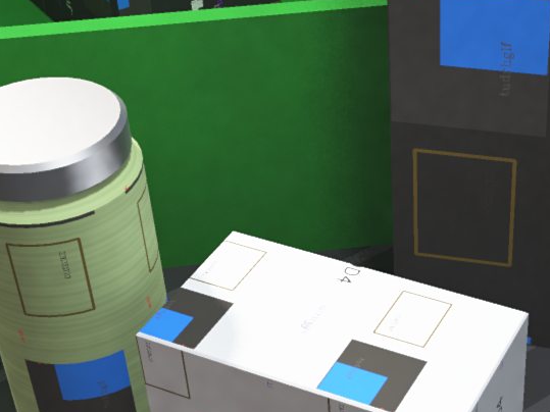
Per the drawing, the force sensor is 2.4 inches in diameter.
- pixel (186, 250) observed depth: 22.1 inches.
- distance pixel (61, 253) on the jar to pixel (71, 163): 1.3 inches.
